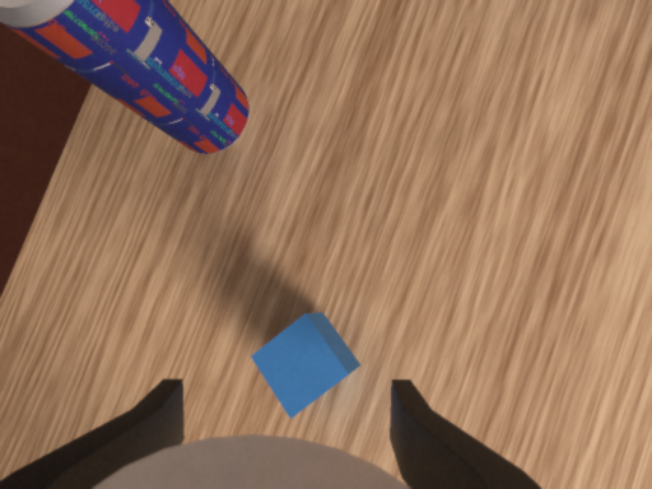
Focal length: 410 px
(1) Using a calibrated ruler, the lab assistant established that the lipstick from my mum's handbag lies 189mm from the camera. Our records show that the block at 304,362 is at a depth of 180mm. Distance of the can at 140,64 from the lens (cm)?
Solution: 16.2
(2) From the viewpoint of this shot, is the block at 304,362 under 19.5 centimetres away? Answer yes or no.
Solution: yes
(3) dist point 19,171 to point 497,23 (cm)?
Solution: 134
